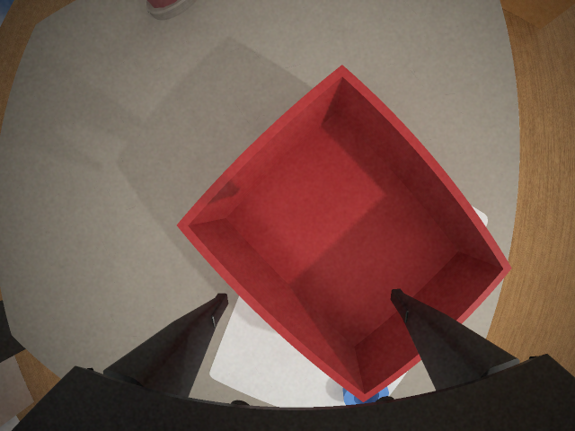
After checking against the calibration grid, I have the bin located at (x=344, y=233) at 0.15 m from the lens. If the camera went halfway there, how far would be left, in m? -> 0.075 m
